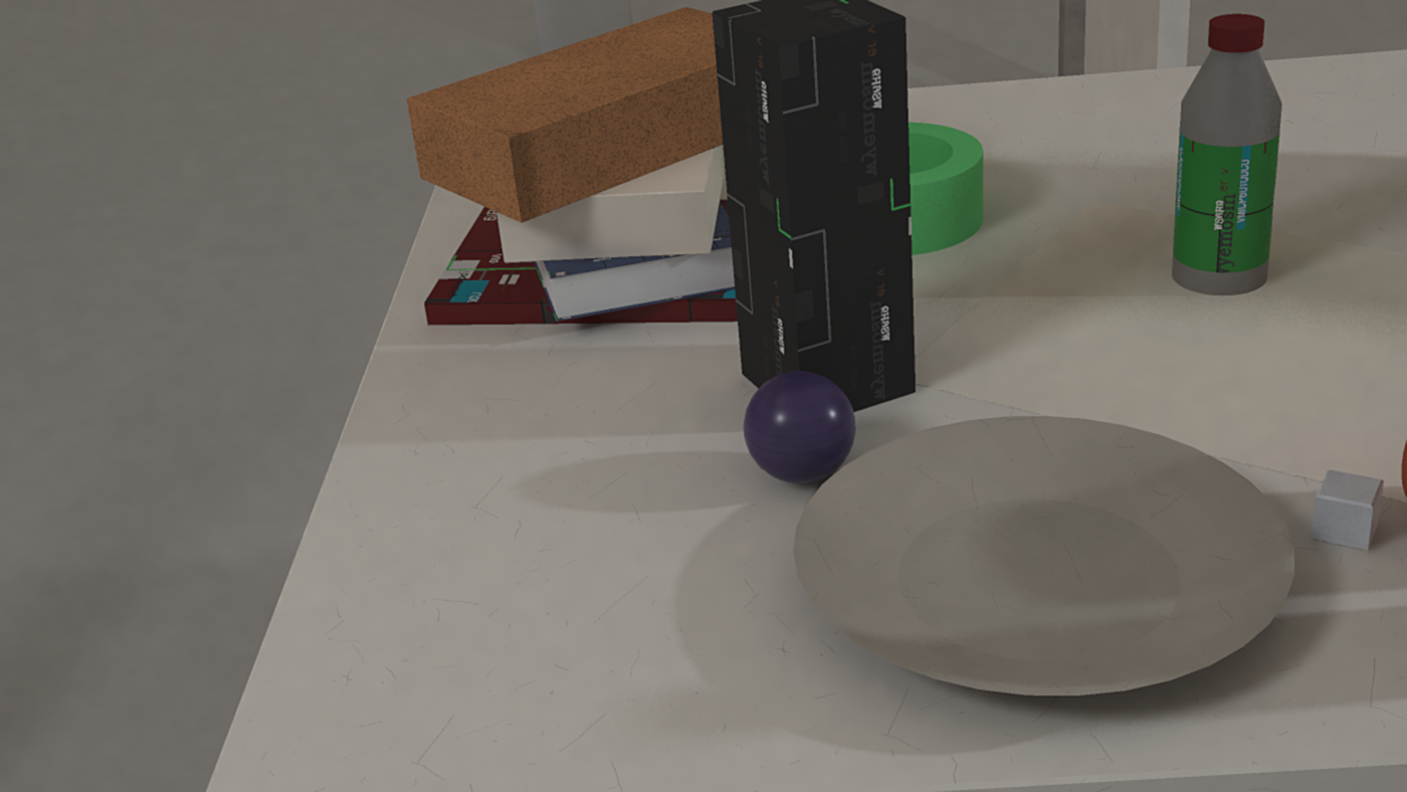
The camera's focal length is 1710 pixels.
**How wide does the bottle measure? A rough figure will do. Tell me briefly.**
Looks like 5 cm.

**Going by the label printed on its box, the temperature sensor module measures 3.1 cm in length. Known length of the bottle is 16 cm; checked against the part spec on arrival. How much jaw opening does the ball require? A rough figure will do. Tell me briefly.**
5 cm wide.

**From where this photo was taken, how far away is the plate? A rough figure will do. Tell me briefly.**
That's 77 cm.

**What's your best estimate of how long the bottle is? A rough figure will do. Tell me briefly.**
According to the information above, 16 cm.

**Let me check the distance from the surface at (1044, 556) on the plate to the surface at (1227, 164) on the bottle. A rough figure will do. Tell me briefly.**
Straight line: 30 cm.

